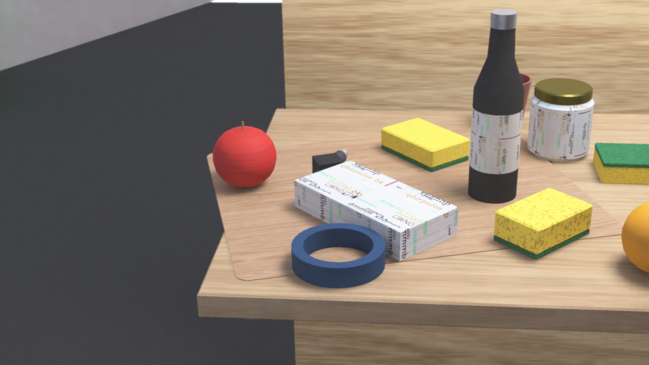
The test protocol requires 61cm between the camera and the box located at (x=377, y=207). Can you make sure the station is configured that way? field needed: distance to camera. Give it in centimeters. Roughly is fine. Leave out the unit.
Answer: 100
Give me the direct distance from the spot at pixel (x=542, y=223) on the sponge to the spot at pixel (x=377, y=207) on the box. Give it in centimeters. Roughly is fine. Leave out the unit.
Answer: 18
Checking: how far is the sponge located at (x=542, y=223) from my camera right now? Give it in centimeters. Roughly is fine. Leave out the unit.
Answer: 96
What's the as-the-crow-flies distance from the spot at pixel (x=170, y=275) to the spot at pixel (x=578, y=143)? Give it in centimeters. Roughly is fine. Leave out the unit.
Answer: 156
